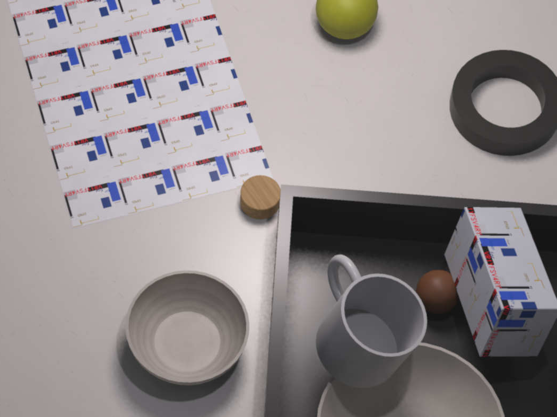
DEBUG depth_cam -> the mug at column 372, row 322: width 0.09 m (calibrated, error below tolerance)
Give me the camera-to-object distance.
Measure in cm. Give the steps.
Real size ≈ 9.0 cm (your figure)
Endpoints: (329, 313), (414, 349)
Size in pixels = √((414 − 329)² + (349 − 313)²) = 92 px
Focal length ≈ 1870 px
Distance = focal length × real size ÷ size in pixels = 1870 × 9.0 ÷ 92 = 182.9 cm
